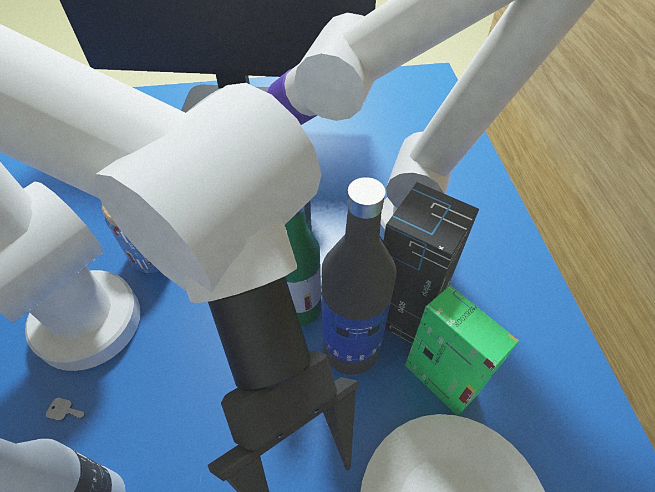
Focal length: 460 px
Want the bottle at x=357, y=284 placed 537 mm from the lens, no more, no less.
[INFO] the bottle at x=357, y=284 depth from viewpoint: 427 mm
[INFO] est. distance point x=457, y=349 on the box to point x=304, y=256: 190 mm
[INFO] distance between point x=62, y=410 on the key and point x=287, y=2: 658 mm
